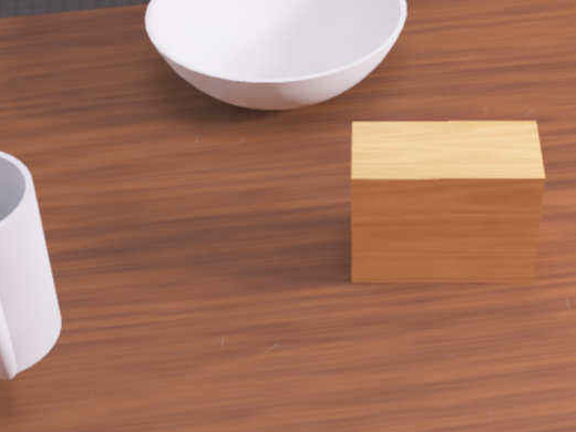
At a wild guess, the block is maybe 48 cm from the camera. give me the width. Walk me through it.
Distance from the camera ~ 64.9 cm
Edges: (351, 201), (541, 201)
Span in pixels = 541 - 351 = 190 px
Focal length ~ 1330 px
Real span = distance from the camera * span in pixels / focal length = 64.9 * 190 / 1330 = 9.3 cm
